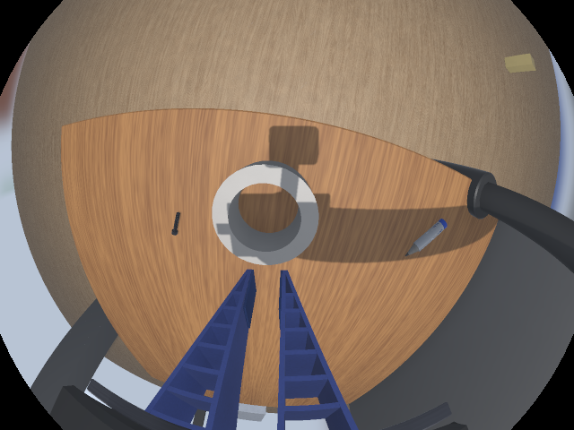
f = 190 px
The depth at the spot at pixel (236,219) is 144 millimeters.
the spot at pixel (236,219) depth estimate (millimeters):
144
